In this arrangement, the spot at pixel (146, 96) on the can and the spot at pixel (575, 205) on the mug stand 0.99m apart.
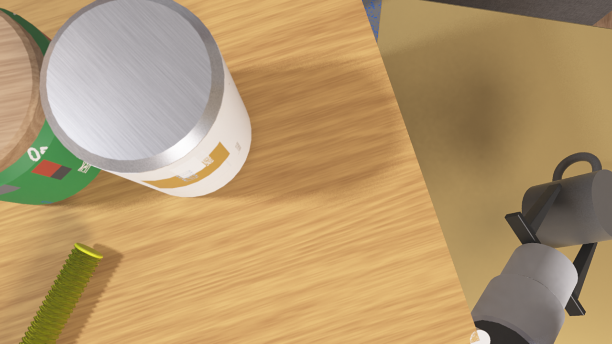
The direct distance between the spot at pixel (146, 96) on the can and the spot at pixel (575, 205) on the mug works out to 0.99m.
